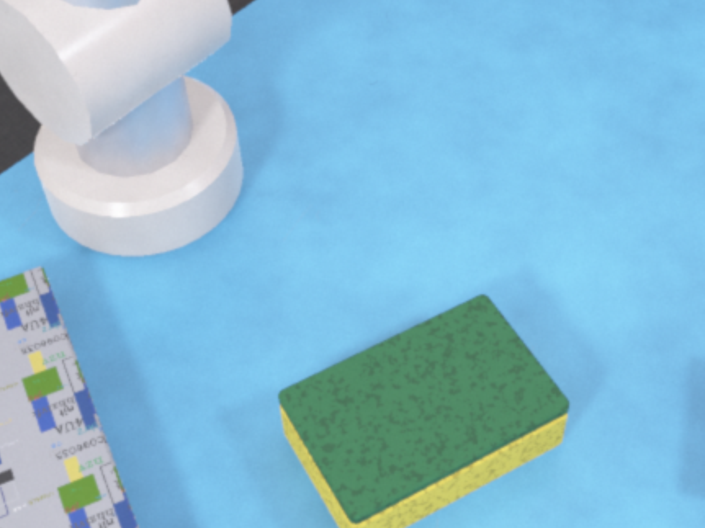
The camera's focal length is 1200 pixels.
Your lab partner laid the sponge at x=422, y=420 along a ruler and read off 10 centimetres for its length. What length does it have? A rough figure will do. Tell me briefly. The true length of the sponge at x=422, y=420, not its pixel size, is 10 centimetres.
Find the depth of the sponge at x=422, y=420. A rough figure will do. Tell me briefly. The sponge at x=422, y=420 is at a depth of 46 centimetres.
